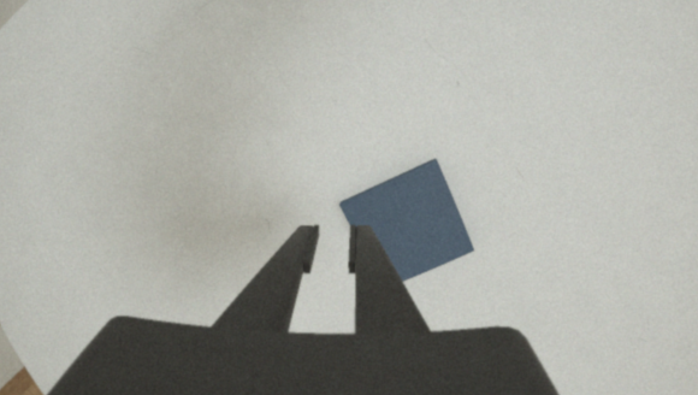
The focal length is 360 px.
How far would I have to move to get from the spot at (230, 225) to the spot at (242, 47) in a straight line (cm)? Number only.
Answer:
13.1
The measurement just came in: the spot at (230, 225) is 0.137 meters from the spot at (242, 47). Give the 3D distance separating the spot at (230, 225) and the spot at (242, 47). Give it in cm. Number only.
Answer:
13.7
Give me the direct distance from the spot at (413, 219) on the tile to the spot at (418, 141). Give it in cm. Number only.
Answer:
5.6
